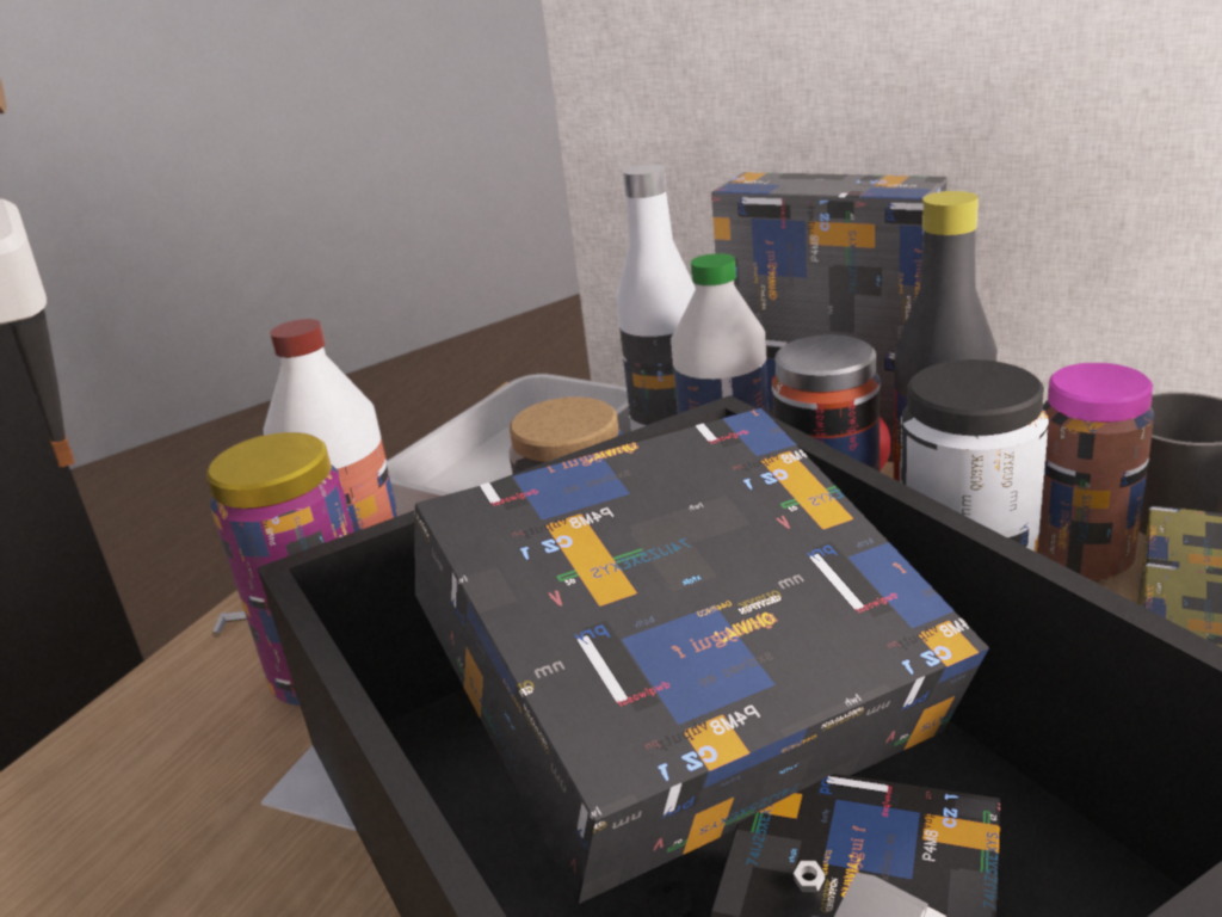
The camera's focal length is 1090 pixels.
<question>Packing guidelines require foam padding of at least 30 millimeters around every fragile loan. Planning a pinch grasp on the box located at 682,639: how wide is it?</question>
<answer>~199 millimeters</answer>
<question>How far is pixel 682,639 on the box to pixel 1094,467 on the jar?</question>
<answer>~322 millimeters</answer>
